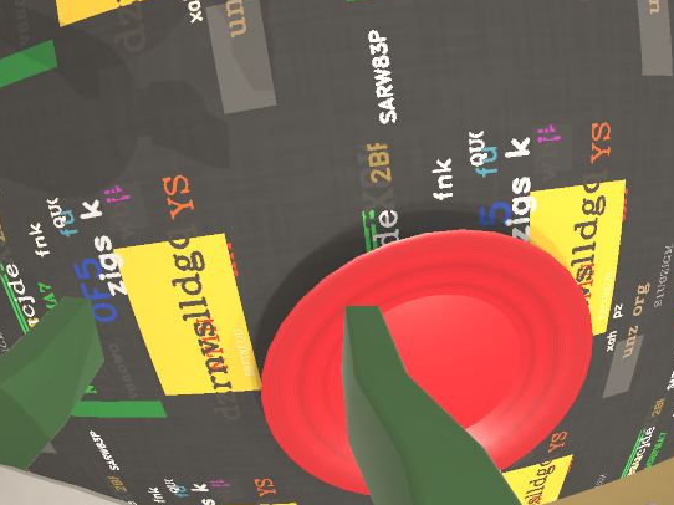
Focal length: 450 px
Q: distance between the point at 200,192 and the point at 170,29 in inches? approx 3.3 inches
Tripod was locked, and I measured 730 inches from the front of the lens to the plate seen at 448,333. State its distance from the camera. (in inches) I think there's been a mix-up: it looks like 10 inches, not 730 inches.
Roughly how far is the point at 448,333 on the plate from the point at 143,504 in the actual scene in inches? Around 11.5 inches, point to point.
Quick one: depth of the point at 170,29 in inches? It's roughly 7.3 inches from the lens.
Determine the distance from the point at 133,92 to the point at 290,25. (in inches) Around 3.3 inches, point to point.
